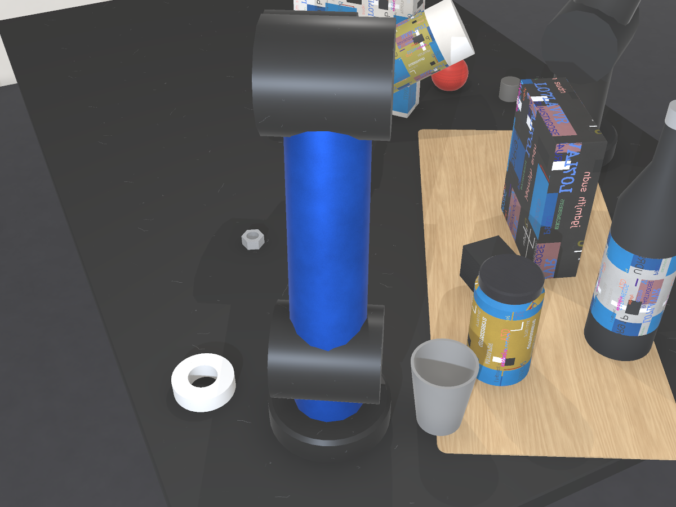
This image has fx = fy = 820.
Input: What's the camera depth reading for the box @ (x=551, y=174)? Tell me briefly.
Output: Approximately 920 millimetres.
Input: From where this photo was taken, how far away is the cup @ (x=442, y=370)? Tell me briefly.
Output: I'd estimate 847 millimetres.
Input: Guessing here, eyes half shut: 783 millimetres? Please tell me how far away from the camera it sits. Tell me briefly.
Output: The depth is 847 millimetres.
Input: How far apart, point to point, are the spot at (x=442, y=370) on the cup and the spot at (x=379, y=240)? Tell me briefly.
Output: About 284 millimetres, straight-line.
